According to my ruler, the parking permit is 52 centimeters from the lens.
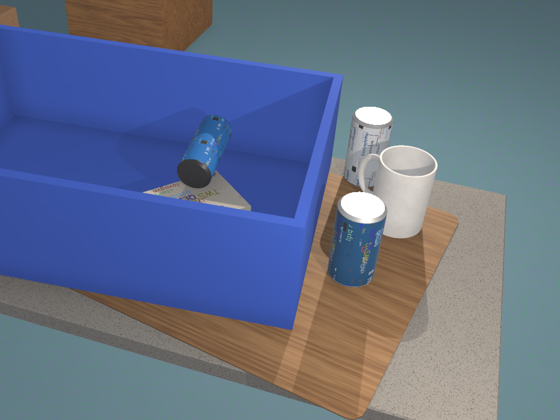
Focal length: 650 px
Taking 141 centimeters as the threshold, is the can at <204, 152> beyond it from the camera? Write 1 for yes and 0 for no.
0
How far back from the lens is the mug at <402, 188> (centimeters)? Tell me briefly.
The mug at <402, 188> sits 94.7 centimeters from the camera.
